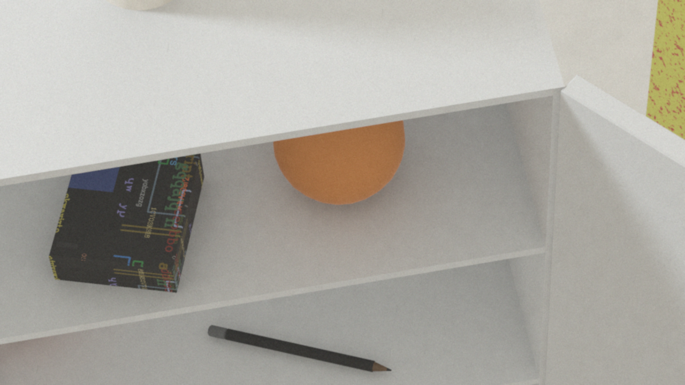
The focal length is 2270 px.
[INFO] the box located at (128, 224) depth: 1.27 m.
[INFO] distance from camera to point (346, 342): 1.42 m.
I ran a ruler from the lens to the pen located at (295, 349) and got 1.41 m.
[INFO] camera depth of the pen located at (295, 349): 1.41 m.
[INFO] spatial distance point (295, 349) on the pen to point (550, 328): 0.17 m.
